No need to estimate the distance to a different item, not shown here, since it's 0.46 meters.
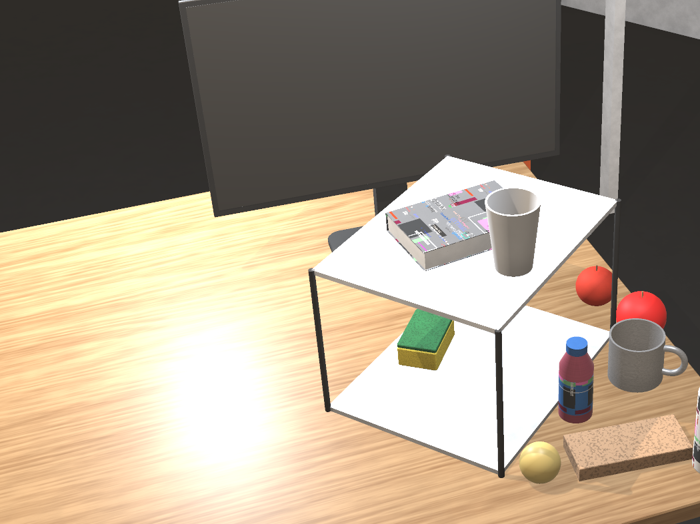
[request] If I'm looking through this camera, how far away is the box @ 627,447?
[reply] 1.75 meters
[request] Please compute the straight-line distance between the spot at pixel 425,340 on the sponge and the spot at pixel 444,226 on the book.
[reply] 0.24 meters
